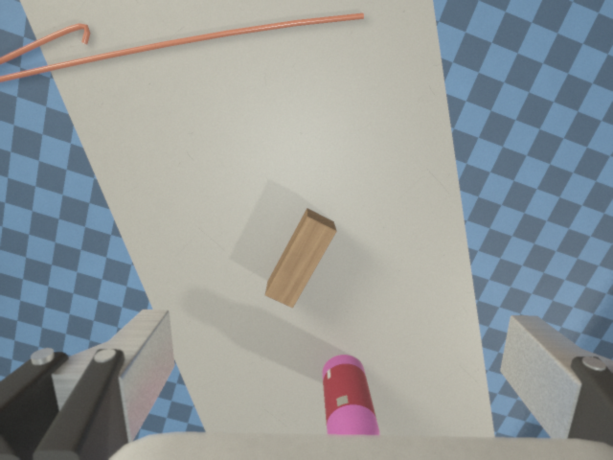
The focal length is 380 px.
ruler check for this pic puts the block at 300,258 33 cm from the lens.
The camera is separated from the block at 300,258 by 33 cm.
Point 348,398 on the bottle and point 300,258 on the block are 13 cm apart.
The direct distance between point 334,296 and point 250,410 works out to 16 cm.
